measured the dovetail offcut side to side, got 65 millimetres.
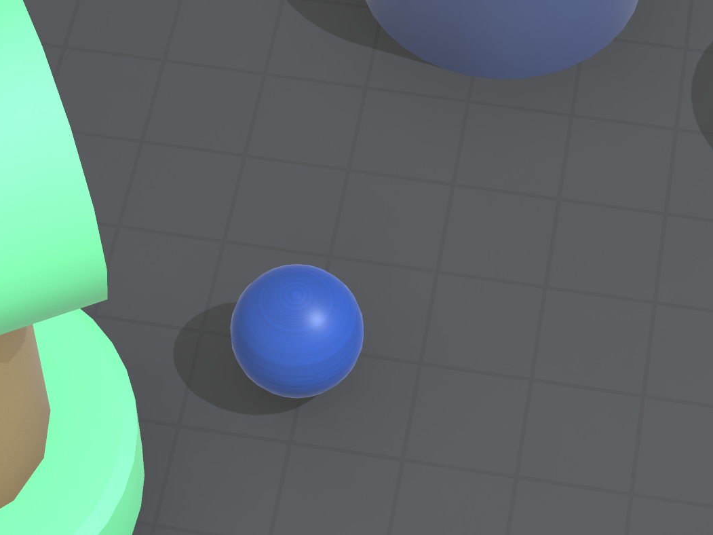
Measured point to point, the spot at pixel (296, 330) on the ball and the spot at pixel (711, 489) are 131 millimetres apart.
